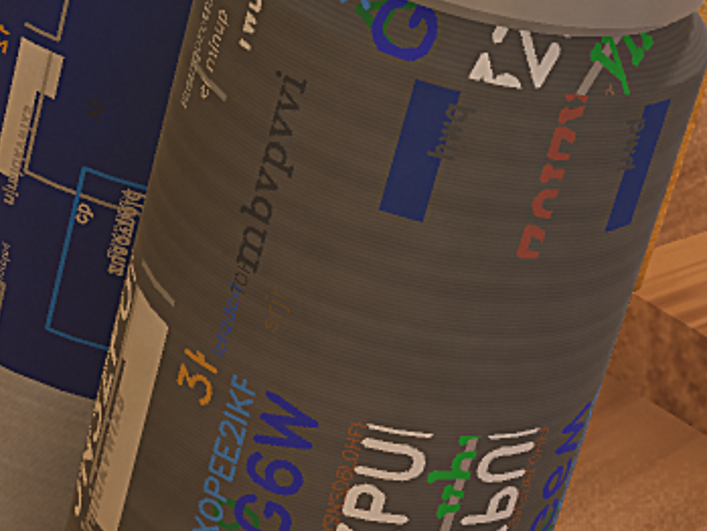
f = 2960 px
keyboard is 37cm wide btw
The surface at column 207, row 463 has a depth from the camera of 35cm.
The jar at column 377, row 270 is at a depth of 33cm.
